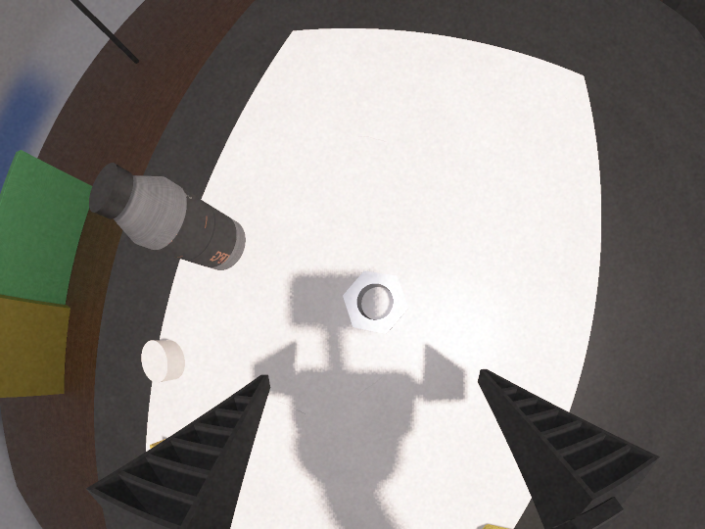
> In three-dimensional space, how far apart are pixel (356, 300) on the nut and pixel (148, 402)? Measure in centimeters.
25.4 centimetres
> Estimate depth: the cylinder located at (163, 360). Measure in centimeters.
20.8 centimetres
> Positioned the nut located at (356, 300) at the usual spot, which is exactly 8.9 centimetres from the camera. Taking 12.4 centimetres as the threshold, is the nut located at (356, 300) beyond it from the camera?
no
